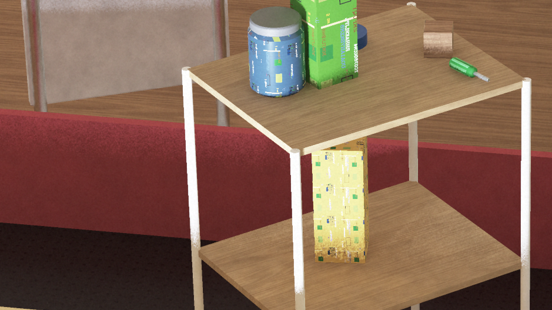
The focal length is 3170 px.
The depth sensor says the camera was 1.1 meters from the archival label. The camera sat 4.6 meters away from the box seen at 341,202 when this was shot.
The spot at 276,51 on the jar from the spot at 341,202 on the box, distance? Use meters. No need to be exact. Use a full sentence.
Measured point to point, the spot at 276,51 on the jar and the spot at 341,202 on the box are 0.3 meters apart.

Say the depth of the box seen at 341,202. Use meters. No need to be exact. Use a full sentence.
The depth at the box seen at 341,202 is 4.6 meters.

